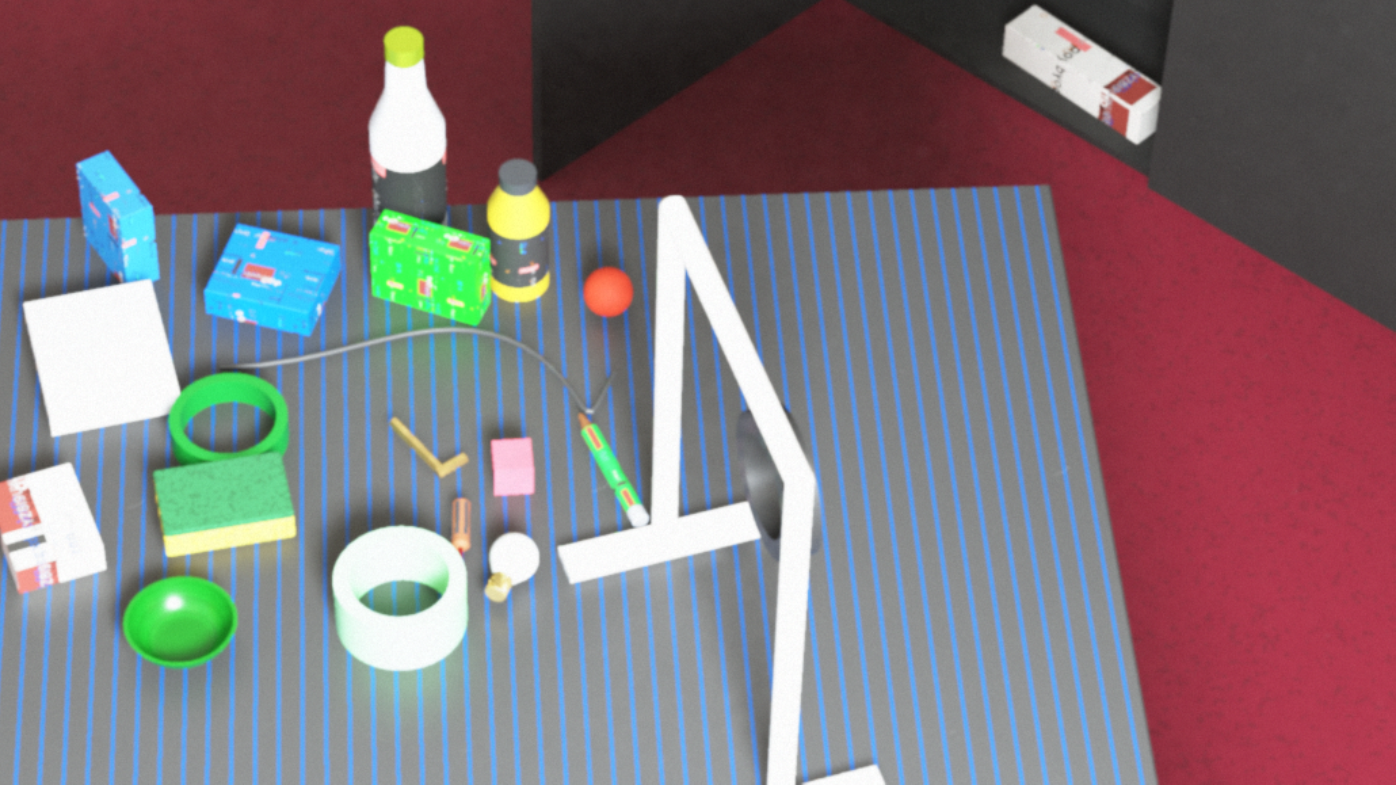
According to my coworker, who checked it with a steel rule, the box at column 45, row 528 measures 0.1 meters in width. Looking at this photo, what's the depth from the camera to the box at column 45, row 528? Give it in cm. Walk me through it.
Real size = 10.0 cm (your figure)
Edges: (0, 541), (90, 514)
Apparent size = √((90 − 0)² + (541 − 514)²) = 94 px
Focal length ≈ 4150 px
Distance from the camera = focal length × real size ÷ apparent size = 4150 × 10.0 ÷ 94 = 441.5 cm
